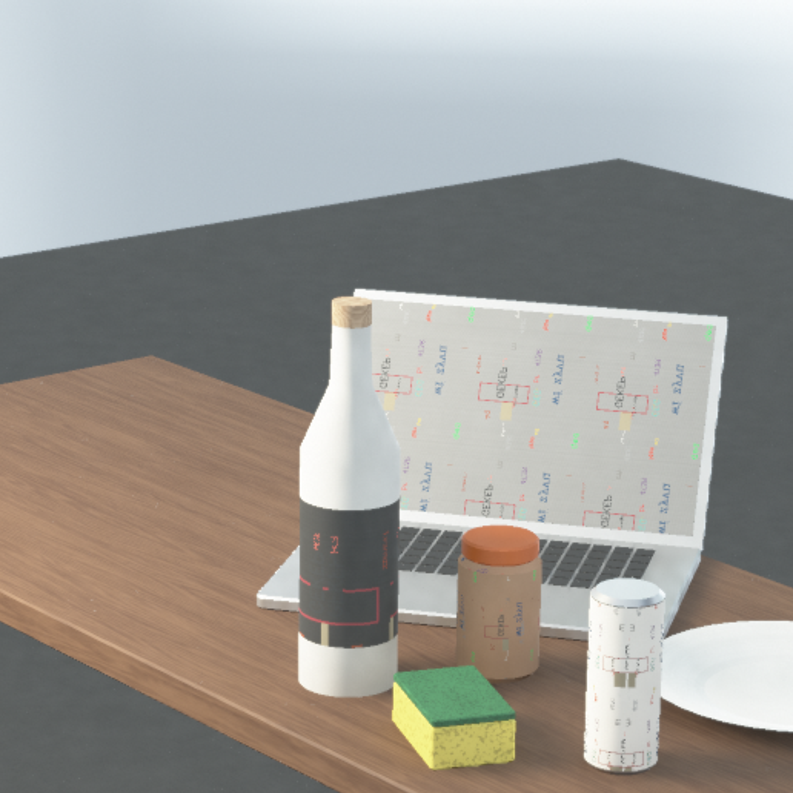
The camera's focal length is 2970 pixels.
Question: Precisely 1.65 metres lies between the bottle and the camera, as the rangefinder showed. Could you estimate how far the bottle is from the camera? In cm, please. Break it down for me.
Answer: Depth = 165.0 cm, as given
So the depth is 165.0 cm.
